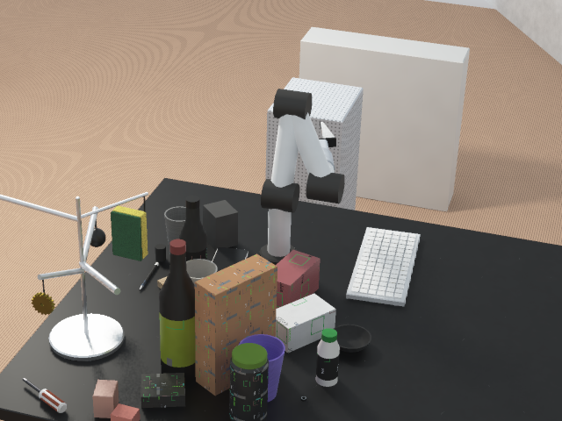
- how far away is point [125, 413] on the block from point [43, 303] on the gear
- 0.28 meters
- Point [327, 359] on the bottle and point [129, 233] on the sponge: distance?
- 0.46 meters
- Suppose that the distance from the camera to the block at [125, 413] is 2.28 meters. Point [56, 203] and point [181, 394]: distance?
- 2.52 meters
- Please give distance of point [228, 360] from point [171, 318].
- 0.14 meters
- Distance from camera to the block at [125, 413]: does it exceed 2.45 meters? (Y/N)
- N
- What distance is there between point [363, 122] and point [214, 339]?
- 2.48 meters
